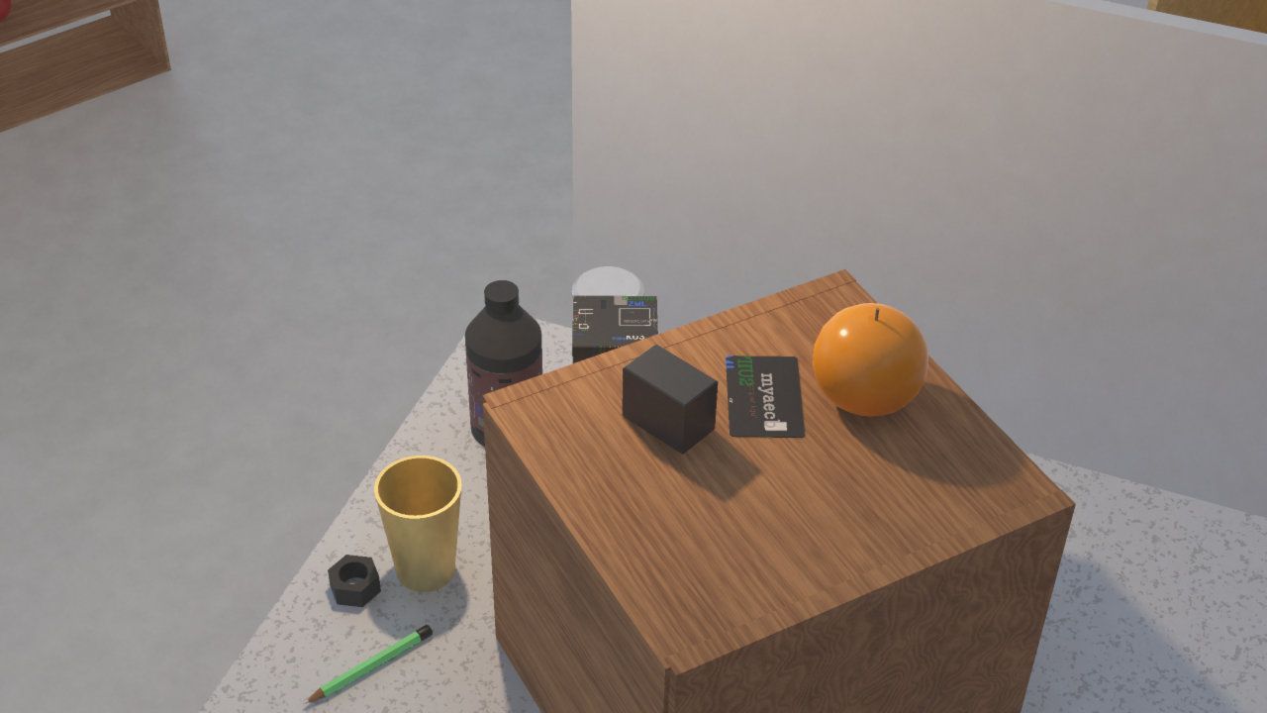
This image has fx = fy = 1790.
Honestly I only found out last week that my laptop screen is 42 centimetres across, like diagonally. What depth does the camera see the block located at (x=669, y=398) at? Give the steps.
Actual span ≈ 7.8 cm
Edge pixels: (623, 368), (714, 427)
Span in the image = sqrt((714 - 623)^2 + (427 - 368)^2) = 108 px
Depth = focal length * actual span / span in the image = 1790 * 7.8 / 108 = 129.3 cm
